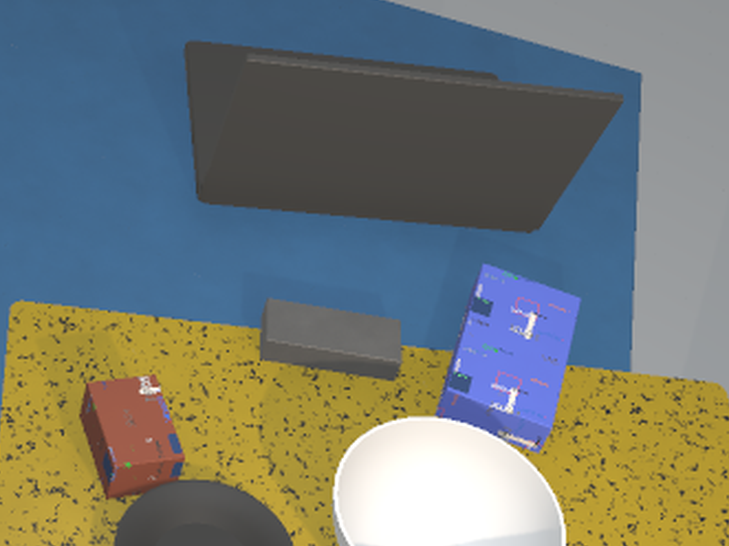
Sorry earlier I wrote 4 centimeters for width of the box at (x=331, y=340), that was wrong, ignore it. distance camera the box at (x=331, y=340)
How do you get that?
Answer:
True size ≈ 5.3 cm
Endpoints: (326, 368), (336, 311)
Size in pixels = √((336 - 326)² + (368 - 311)²) = 58 px
Focal length ≈ 1730 px
Depth = focal length × true size / size in pixels = 1730 × 5.3 / 58 = 158.1 cm
